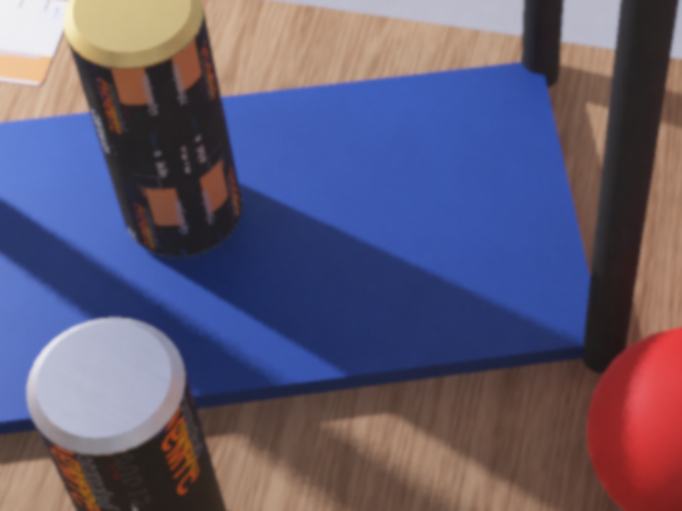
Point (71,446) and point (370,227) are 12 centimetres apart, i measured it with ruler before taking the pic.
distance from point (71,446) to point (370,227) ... 12 centimetres
